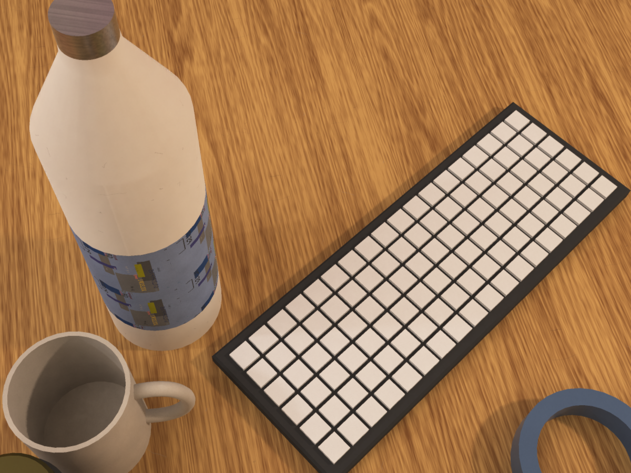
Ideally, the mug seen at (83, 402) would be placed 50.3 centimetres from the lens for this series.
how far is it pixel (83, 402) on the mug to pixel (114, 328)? roughly 6.3 centimetres
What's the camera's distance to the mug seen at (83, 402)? The mug seen at (83, 402) sits about 59.6 centimetres away.
